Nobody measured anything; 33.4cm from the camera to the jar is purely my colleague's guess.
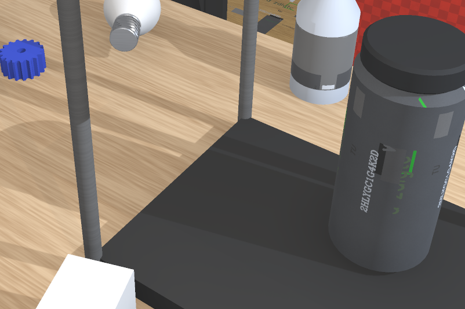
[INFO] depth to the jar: 38.1cm.
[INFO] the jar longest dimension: 15.6cm.
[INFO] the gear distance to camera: 62.5cm.
